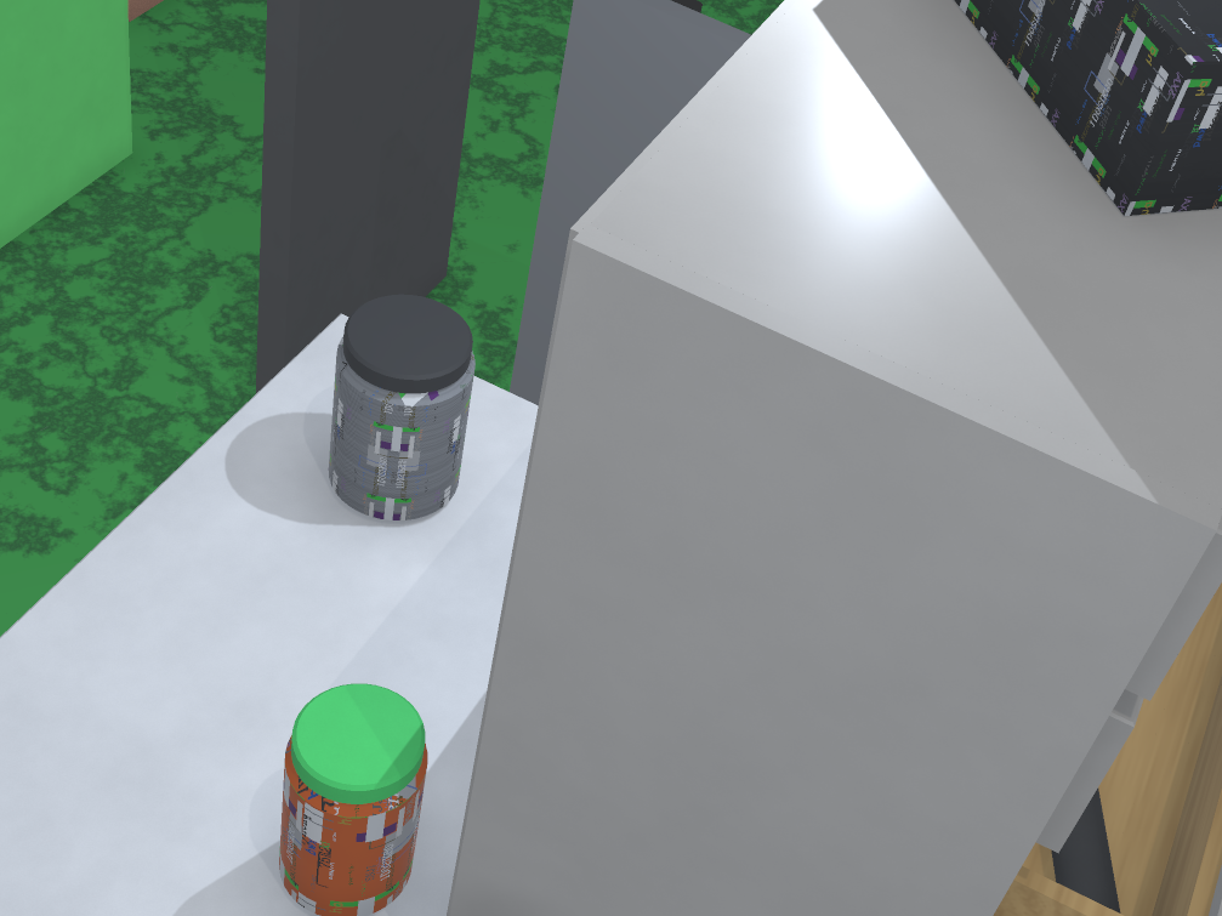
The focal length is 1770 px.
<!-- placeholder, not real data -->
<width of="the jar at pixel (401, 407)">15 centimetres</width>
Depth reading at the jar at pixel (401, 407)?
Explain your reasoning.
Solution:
Real size ≈ 7.8 cm
Edge pixels: (334, 402), (467, 412)
Size in the image = √((467 - 334)² + (412 - 402)²) = 133 px
Distance = focal length × real size / size in the image = 1770 × 7.8 / 133 = 103.8 cm
